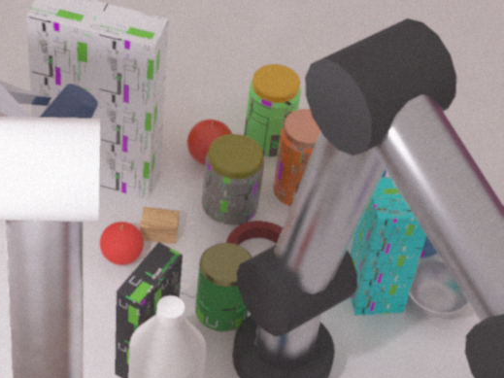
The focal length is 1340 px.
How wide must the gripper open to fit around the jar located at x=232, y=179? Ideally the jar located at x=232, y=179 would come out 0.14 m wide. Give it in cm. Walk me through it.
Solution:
Distance ≈ 191.5 cm
Edges: (204, 176), (261, 182)
Span in pixels = √((261 − 204)² + (182 − 176)²) = 57 px
Physical span = distance × span in pixels / focal length = 191.5 × 57 / 1340 = 8.1 cm
